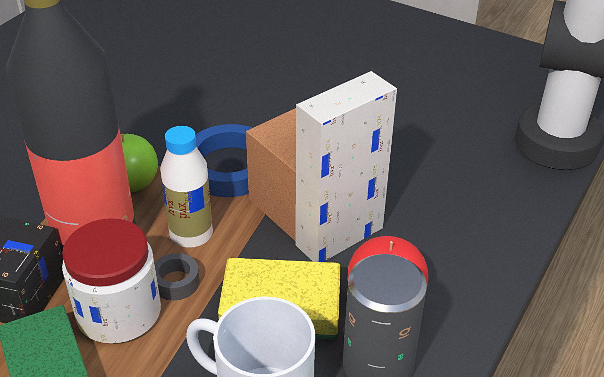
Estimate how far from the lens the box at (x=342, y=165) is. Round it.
About 80 cm.
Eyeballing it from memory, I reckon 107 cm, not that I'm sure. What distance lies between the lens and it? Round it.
Roughly 80 cm.
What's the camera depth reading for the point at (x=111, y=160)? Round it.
79 cm, roughly.
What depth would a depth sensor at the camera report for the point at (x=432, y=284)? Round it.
The depth is 85 cm.
